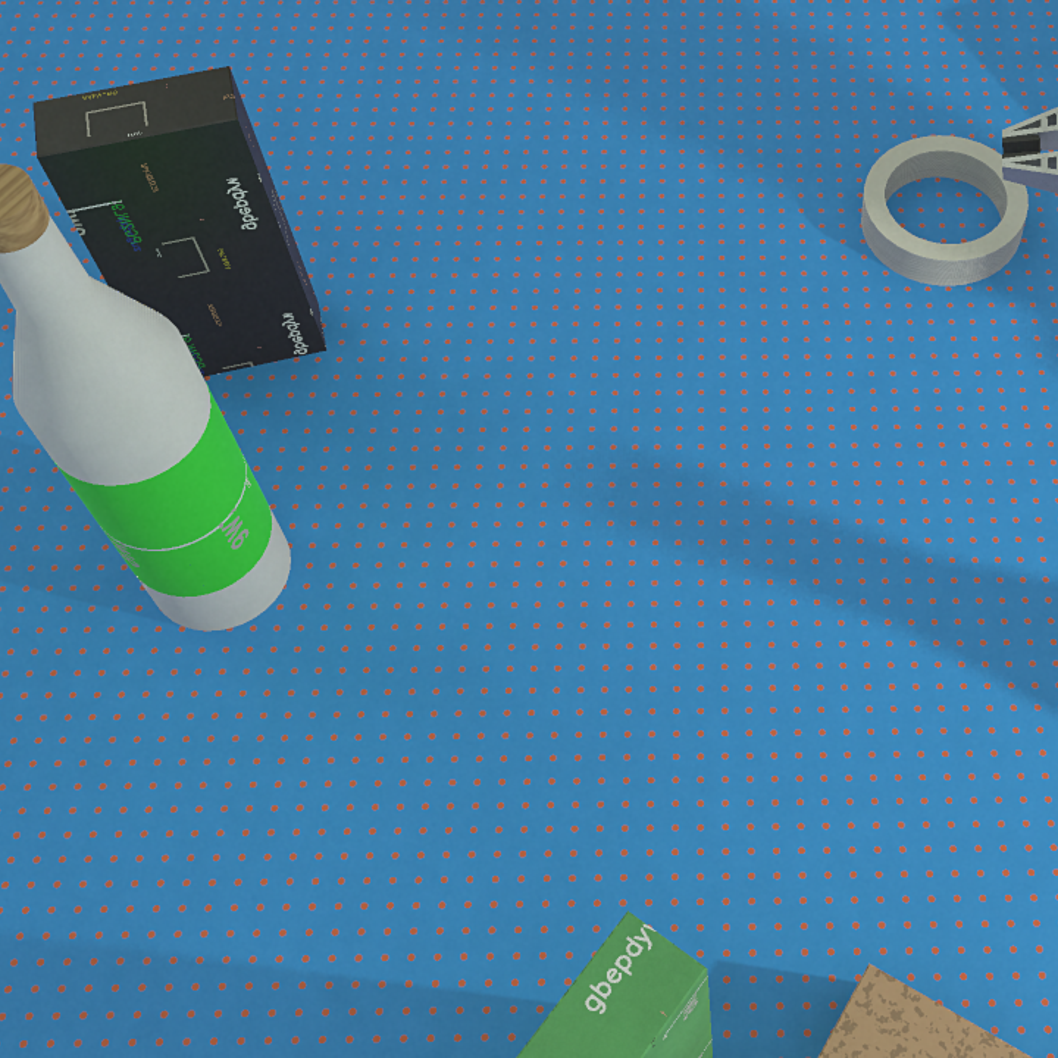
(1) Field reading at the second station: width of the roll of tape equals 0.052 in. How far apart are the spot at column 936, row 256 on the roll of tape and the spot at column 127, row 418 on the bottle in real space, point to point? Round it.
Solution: About 19 in, straight-line.
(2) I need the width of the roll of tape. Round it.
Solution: Roughly 4 in. The 0.052 in figure must have the wrong number or unit.
